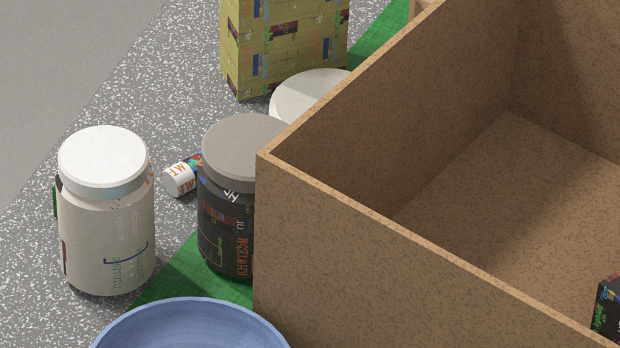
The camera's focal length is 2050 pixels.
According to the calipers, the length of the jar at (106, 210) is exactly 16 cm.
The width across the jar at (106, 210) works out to 9 cm.
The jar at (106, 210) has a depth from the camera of 182 cm.
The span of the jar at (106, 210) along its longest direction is 16 cm.
